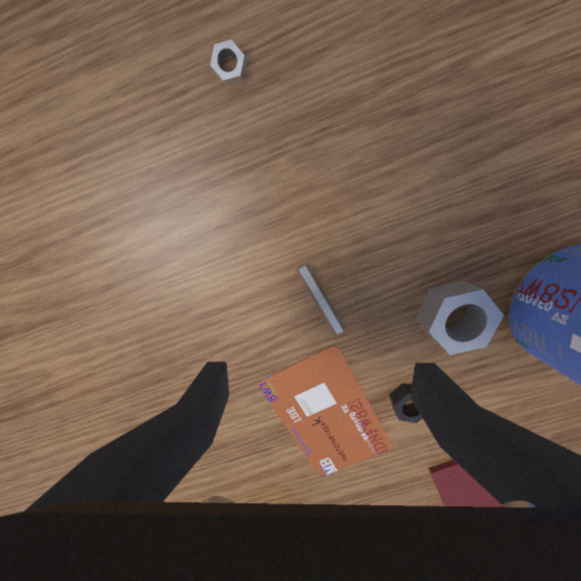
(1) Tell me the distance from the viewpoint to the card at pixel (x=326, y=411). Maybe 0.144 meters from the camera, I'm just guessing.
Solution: About 0.177 meters
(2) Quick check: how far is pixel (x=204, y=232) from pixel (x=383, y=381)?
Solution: About 0.134 meters
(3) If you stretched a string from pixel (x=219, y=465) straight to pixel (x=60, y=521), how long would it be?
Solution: About 0.195 meters
